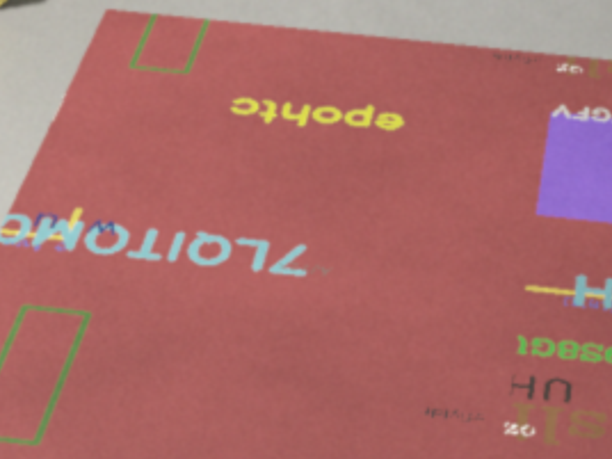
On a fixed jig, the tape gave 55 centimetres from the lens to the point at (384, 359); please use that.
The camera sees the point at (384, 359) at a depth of 55 centimetres.
